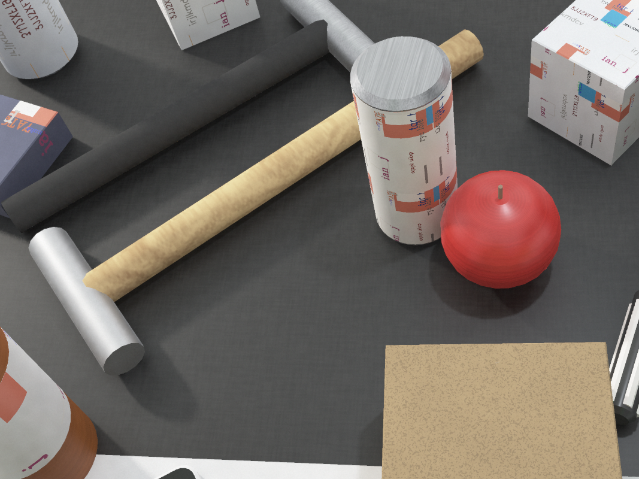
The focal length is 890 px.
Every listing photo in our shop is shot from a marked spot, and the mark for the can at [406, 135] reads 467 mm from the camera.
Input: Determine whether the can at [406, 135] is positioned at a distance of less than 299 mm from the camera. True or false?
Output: False.
